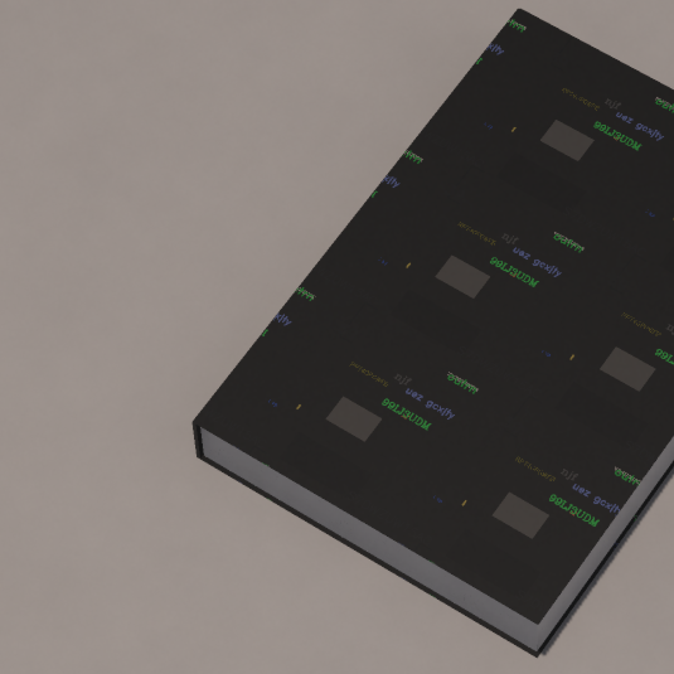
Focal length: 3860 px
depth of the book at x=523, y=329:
1.62 metres
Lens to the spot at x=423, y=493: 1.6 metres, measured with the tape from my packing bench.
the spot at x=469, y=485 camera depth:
1.6 metres
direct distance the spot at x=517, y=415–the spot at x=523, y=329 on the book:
0.04 metres
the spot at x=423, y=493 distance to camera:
1.6 metres
